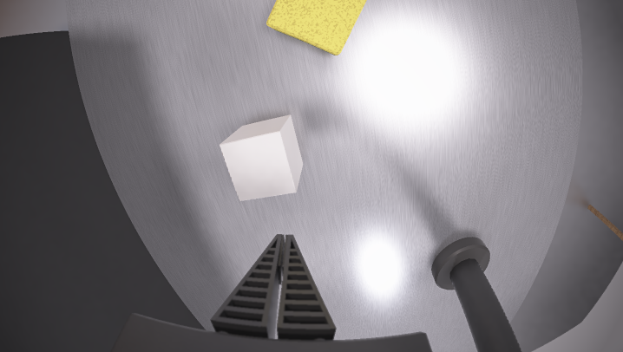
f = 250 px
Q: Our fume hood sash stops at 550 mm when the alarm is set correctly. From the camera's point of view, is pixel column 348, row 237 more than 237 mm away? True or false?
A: true
